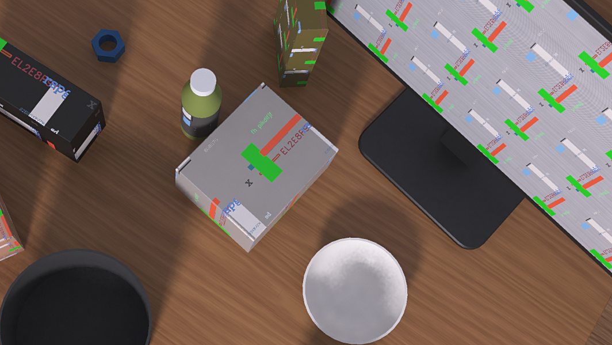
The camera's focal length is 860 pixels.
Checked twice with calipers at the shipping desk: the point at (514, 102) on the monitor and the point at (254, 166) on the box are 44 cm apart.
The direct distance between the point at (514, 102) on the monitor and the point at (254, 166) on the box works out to 44 cm.
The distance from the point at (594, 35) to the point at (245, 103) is 61.6 cm.
